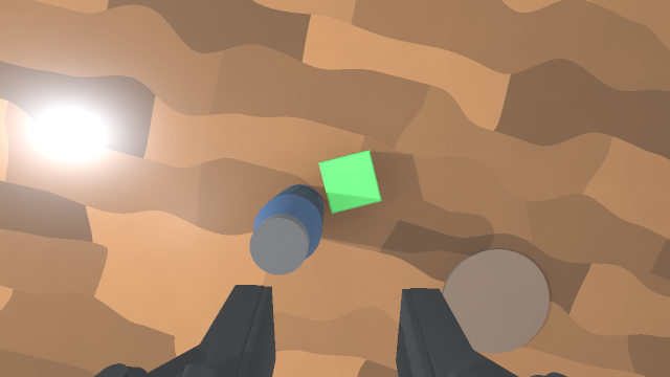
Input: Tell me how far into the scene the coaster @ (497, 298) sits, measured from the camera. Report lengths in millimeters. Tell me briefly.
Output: Roughly 332mm.
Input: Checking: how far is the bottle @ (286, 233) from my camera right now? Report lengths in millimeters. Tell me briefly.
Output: 194mm, roughly.
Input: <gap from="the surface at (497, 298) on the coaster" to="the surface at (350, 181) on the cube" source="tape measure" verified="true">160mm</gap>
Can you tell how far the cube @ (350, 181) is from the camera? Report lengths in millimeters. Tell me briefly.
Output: That's 264mm.
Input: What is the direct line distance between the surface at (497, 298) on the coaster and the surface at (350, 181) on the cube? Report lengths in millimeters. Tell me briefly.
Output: I'll go with the given 160mm.
